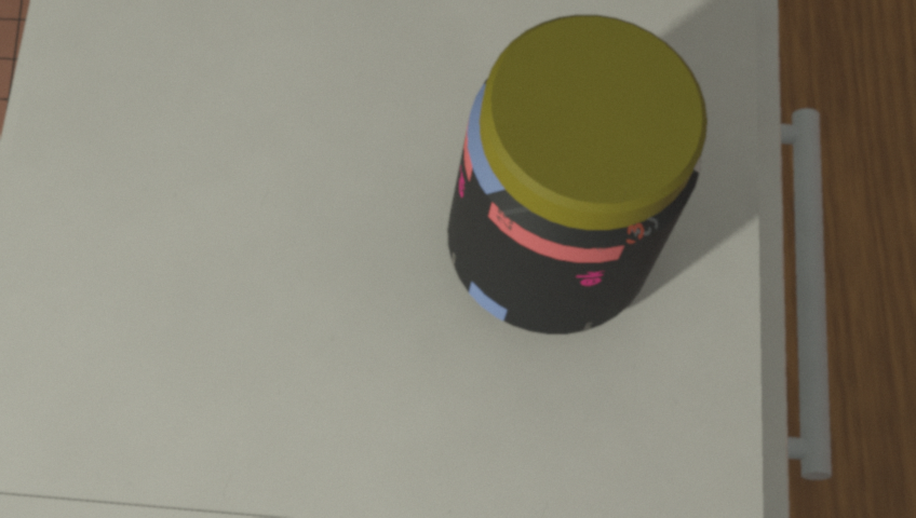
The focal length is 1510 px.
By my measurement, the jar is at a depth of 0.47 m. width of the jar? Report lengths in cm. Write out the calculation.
Depth ≈ 47.0 cm (your figure)
Edge pixels: (468, 121), (674, 225)
Apparent size = √((674 - 468)² + (225 - 121)²) = 231 px
Actual size = depth × apparent size / focal length = 47.0 × 231 / 1510 = 7.2 cm
